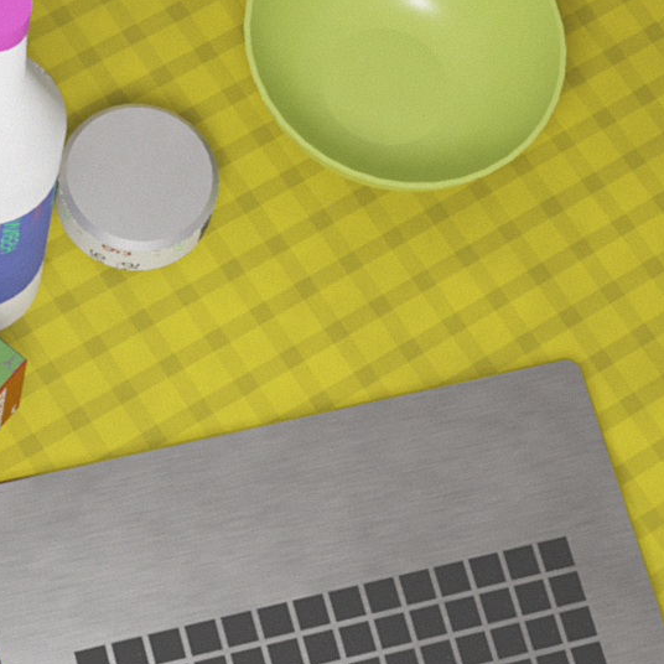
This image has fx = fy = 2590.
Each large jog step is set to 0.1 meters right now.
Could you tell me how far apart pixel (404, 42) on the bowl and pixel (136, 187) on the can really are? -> 0.19 meters
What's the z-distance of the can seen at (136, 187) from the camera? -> 1.35 meters
